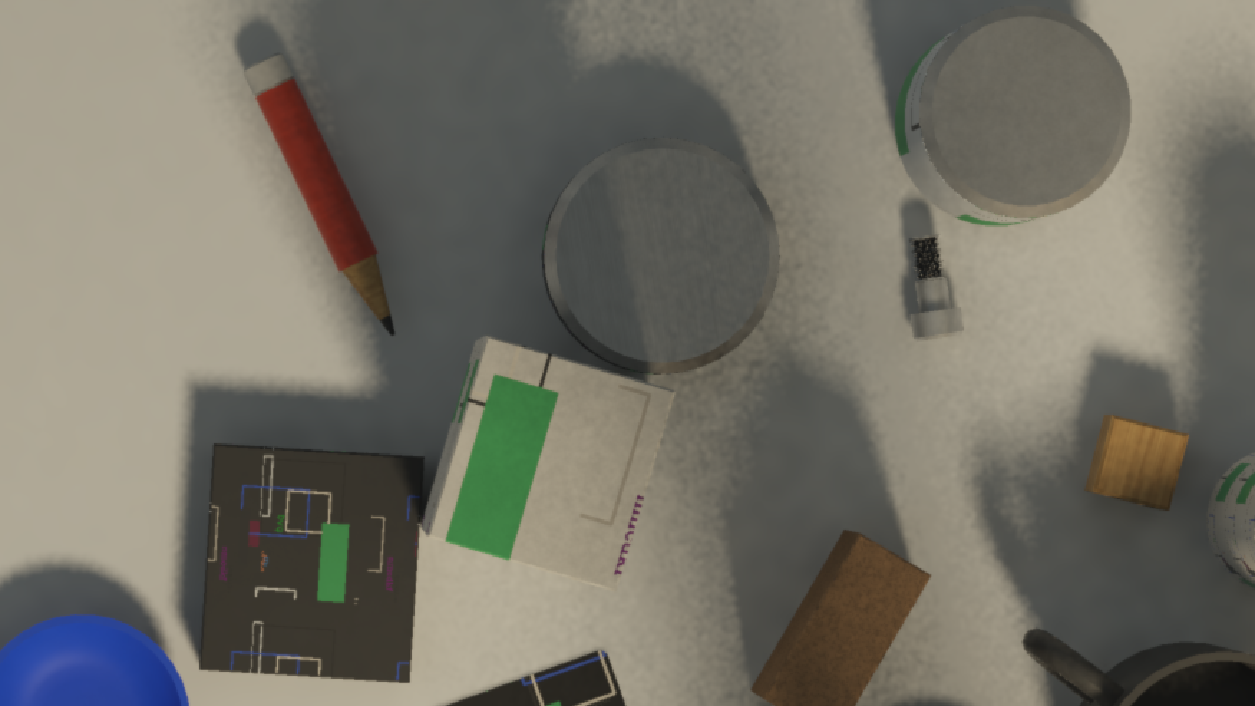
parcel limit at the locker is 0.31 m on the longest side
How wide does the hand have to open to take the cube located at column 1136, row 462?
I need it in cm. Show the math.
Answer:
Depth ≈ 238.3 cm
Edge pixels: (1094, 451), (1177, 473)
Apparent size = √((1177 − 1094)² + (473 − 451)²) = 86 px
Focal length ≈ 6600 px
Actual size = depth × apparent size / focal length = 238.3 × 86 / 6600 = 3.1 cm
